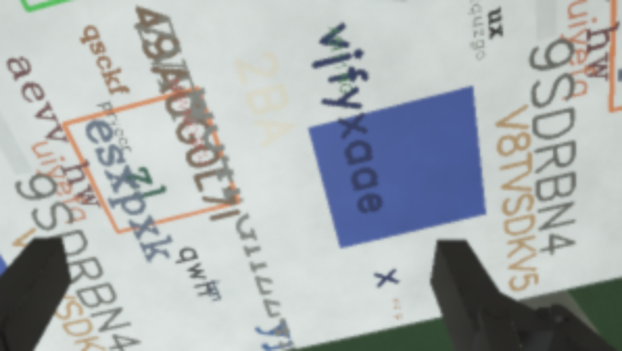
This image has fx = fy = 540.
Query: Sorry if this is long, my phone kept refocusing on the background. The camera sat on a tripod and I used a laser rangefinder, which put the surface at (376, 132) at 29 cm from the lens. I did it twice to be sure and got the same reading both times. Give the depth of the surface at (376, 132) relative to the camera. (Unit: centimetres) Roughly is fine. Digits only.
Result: 29
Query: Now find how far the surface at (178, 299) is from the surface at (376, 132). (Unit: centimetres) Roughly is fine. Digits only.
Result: 16
